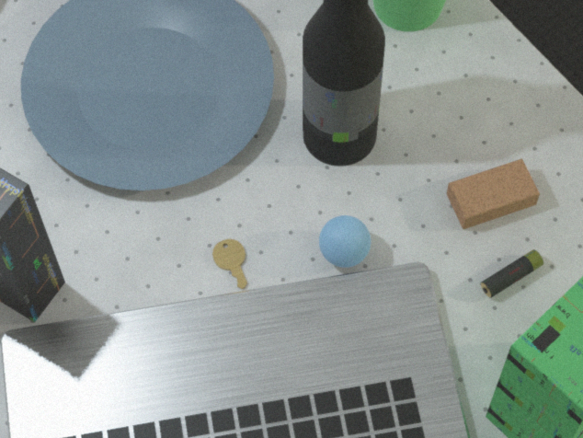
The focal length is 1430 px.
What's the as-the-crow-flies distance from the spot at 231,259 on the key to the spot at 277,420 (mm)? It comes to 138 mm.
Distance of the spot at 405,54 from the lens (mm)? Somewhere near 1186 mm.
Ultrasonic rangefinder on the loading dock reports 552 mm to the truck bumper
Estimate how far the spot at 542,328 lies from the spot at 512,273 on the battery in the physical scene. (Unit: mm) I'd say 164 mm.
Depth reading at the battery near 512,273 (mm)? About 1083 mm from the camera.
